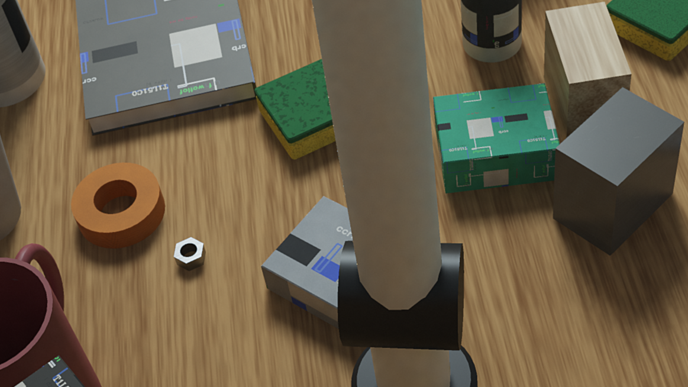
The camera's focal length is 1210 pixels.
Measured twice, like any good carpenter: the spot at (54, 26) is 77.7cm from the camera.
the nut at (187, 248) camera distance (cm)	64.7
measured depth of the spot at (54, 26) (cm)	77.7
